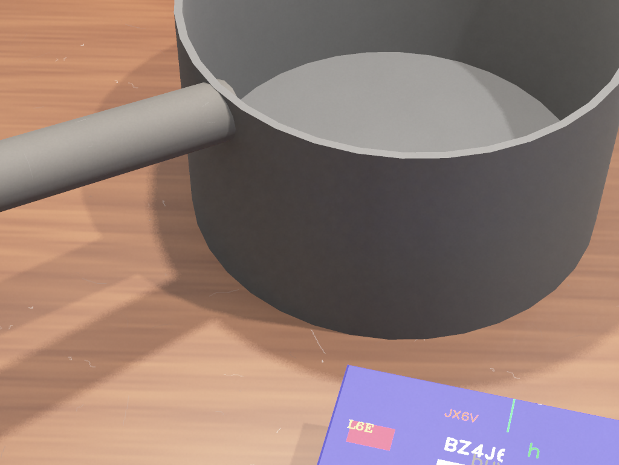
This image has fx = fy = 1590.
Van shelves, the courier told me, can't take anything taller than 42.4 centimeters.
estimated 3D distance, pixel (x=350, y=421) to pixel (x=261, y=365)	7.1 centimeters
